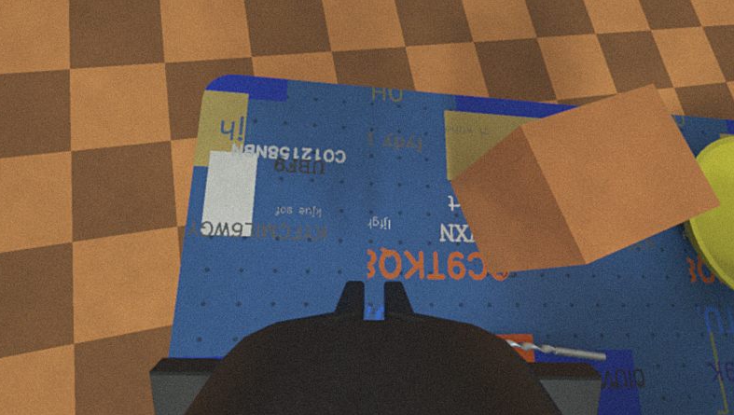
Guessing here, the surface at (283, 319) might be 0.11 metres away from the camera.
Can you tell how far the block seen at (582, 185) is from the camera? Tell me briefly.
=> Maybe 0.114 metres.
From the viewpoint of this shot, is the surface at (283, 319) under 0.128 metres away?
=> No
